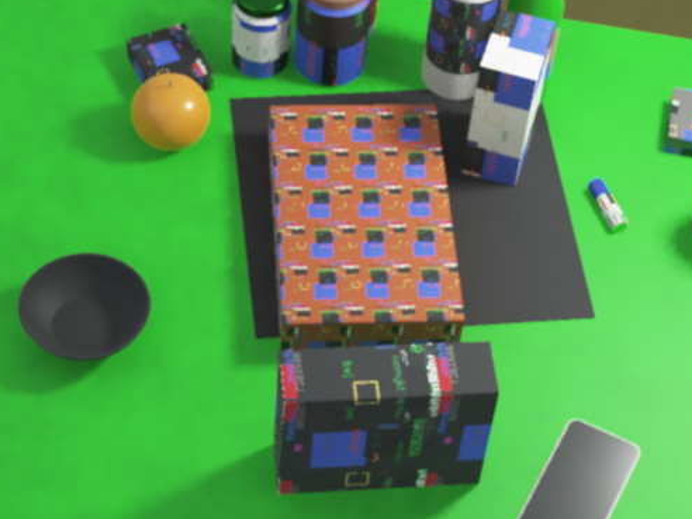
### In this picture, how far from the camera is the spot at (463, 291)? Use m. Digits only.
1.94

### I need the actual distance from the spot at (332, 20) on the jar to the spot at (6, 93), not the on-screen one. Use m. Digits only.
0.37

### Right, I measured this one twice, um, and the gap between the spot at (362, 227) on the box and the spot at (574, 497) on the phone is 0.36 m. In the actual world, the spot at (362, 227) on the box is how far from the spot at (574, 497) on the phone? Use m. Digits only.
0.36

